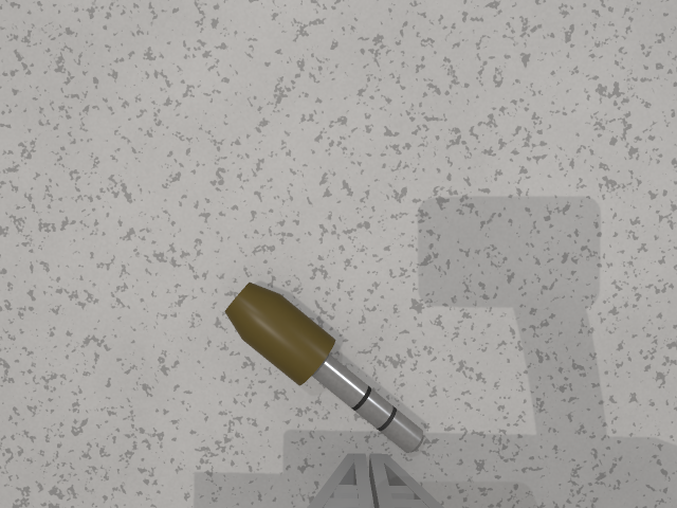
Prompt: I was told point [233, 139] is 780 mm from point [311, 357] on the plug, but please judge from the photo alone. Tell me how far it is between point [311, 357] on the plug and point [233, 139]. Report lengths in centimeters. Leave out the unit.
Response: 5.3

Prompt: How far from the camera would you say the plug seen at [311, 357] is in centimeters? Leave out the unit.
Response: 11.1

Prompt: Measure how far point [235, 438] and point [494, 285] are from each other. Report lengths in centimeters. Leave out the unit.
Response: 7.3

